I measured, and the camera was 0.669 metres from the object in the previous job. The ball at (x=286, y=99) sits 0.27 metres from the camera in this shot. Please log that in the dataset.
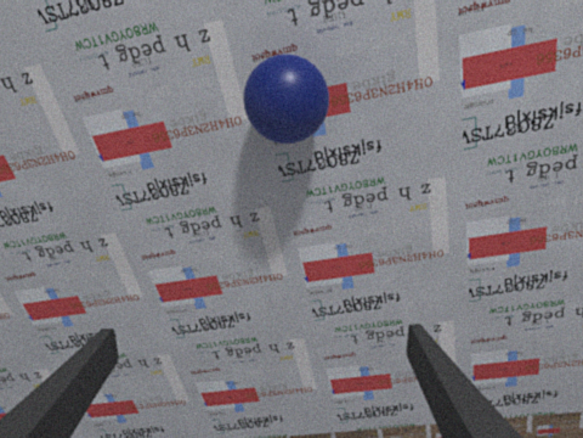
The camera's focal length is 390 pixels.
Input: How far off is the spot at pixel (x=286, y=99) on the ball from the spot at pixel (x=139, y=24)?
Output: I get 0.149 metres.
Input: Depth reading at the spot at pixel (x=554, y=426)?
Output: 1.625 metres.
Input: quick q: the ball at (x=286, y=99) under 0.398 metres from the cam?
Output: yes
